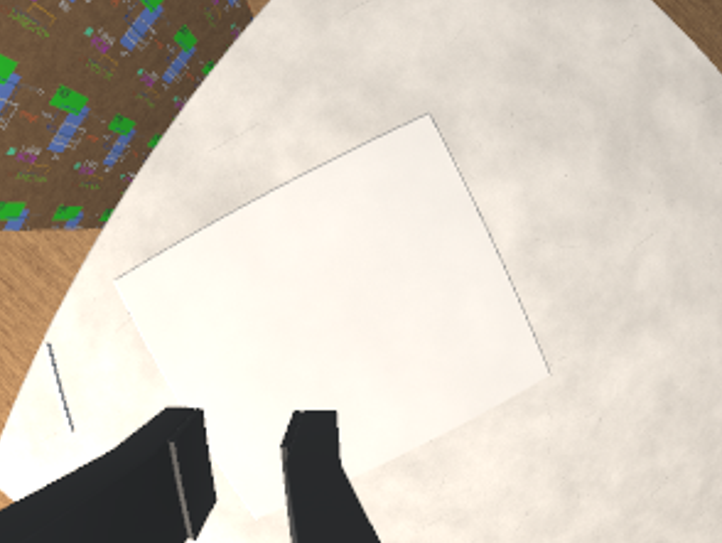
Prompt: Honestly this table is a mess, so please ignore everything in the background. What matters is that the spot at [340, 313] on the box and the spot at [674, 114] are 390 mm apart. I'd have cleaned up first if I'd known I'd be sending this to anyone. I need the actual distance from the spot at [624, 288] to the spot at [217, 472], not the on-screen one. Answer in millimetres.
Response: about 415 mm

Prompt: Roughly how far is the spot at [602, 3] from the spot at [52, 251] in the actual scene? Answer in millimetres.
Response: about 1785 mm

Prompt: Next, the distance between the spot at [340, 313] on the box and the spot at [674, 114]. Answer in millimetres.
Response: 390 mm

